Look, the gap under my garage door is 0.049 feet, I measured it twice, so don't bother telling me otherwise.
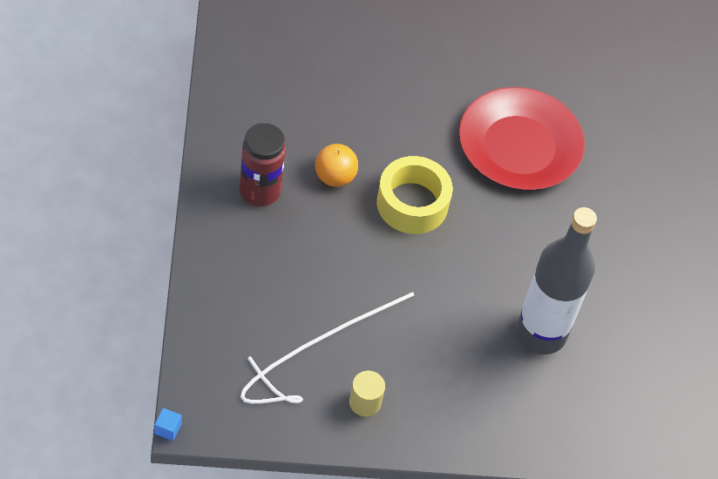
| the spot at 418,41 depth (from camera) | 9 feet |
